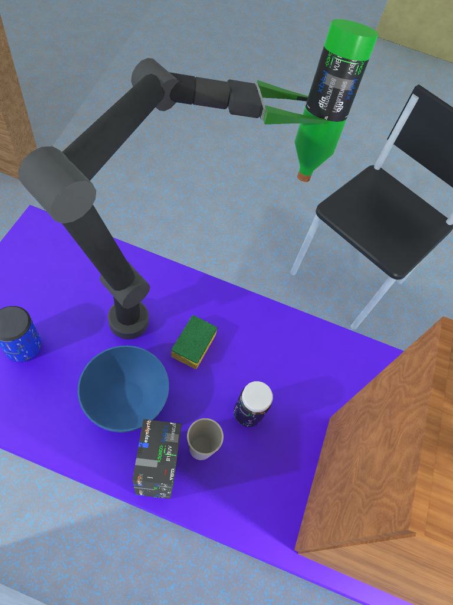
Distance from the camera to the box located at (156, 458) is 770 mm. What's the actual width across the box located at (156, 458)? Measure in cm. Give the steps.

Distance from the camera ≈ 77.0 cm (your figure)
Edge pixels: (136, 456), (176, 461)
Apparent size = √((176 - 136)² + (461 - 456)²) = 40 px
Focal length ≈ 480 px
Physical size = distance from the camera · apparent size / focal length = 77.0 · 40 / 480 = 6.4 cm
